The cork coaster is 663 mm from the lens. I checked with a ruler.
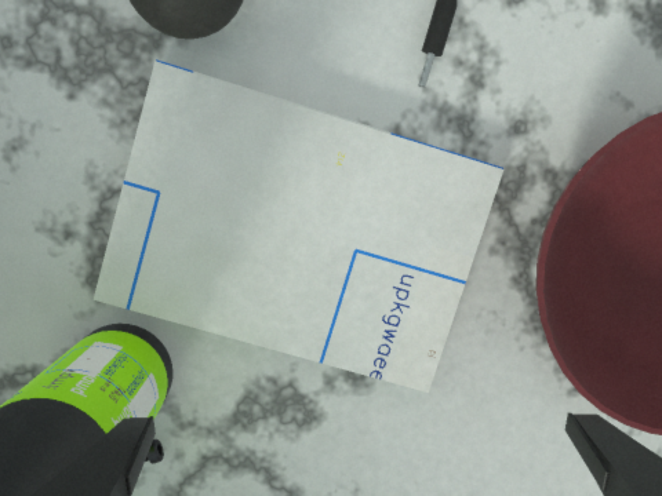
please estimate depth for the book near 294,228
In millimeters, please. 300
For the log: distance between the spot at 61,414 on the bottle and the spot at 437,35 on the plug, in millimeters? 241
